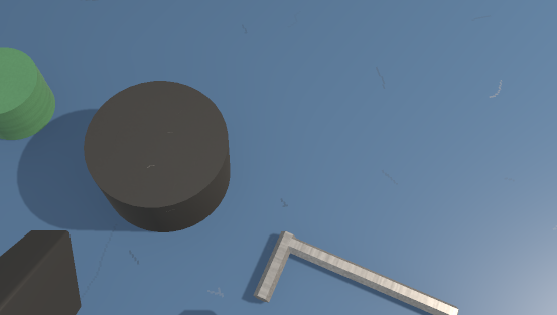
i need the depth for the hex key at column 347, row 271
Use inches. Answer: It's about 6.8in away.
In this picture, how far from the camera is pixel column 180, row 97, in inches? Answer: Approximately 6.9in.
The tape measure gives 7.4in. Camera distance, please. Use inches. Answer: No need to estimate: it's 7.4in.
